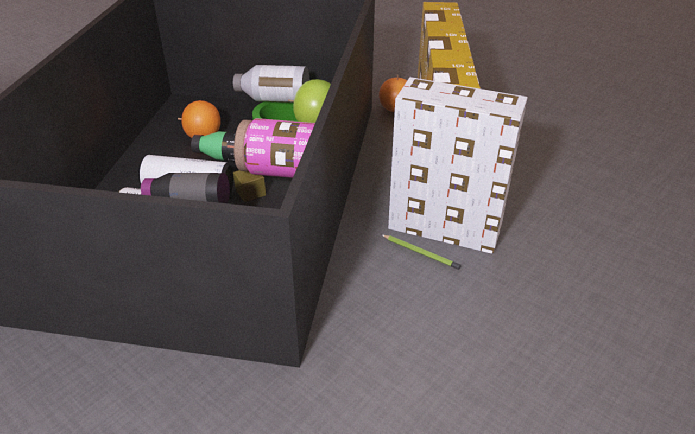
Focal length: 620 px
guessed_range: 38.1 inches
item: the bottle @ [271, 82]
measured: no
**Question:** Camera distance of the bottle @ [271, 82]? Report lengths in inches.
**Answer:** 41 inches

